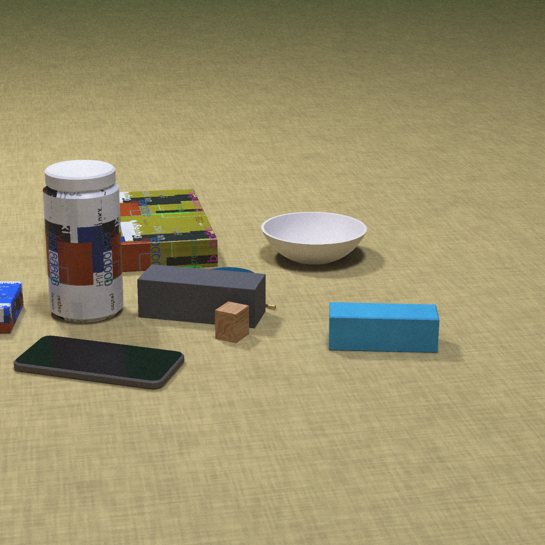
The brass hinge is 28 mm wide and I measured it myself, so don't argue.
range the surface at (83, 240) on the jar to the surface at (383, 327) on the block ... 296 mm
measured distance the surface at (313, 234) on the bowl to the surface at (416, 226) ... 148 mm
